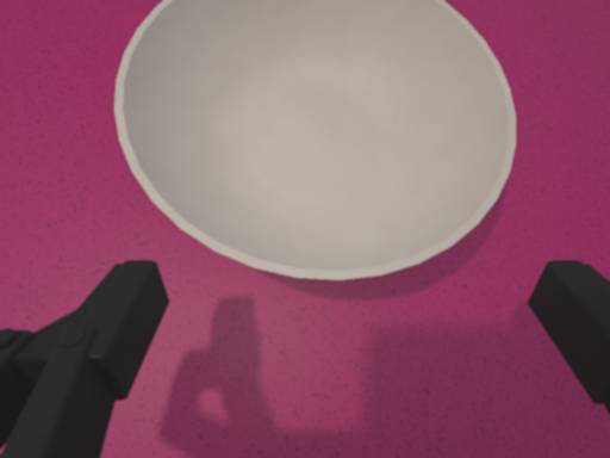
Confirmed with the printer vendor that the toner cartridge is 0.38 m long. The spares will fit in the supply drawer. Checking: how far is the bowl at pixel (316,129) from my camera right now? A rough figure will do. 0.18 m
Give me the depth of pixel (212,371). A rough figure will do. 0.14 m
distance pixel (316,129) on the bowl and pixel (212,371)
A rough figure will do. 0.12 m
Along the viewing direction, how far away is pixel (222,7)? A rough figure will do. 0.17 m
